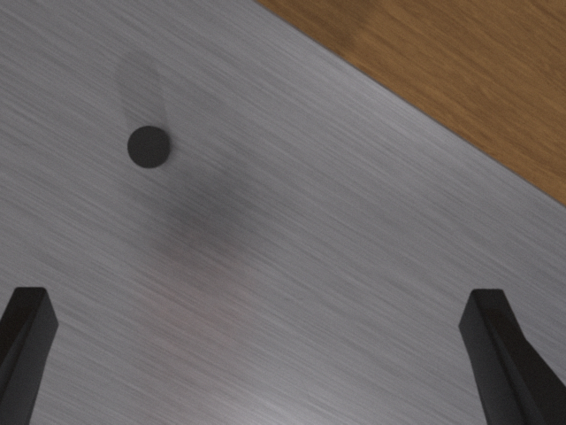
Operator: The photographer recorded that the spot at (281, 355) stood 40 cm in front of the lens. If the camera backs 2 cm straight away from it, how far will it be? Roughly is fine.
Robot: 42 cm
